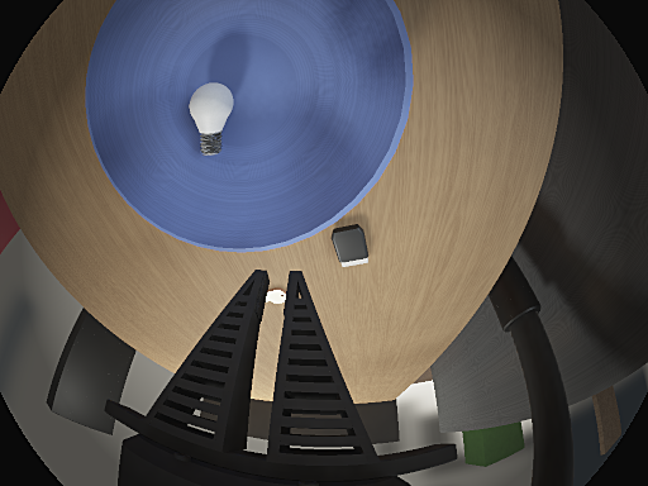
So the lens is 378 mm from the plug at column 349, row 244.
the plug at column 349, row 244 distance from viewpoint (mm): 378
